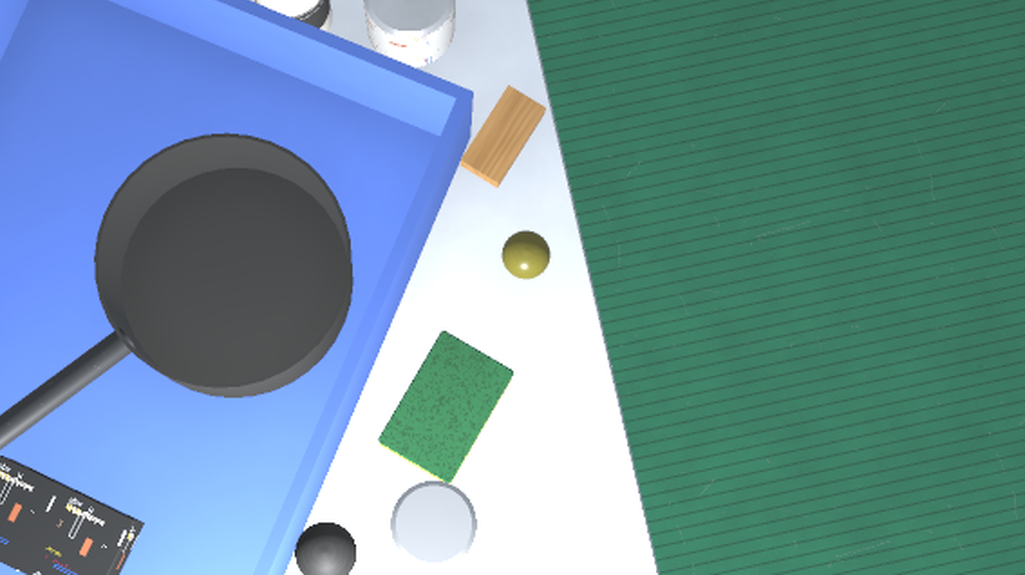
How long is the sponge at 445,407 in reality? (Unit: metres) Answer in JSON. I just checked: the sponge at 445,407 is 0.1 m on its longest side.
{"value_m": 0.1}
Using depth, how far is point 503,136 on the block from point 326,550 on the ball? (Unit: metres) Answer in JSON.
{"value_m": 0.35}
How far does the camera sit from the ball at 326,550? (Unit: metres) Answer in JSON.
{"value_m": 1.74}
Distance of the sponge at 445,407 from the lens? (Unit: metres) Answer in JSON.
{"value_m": 1.78}
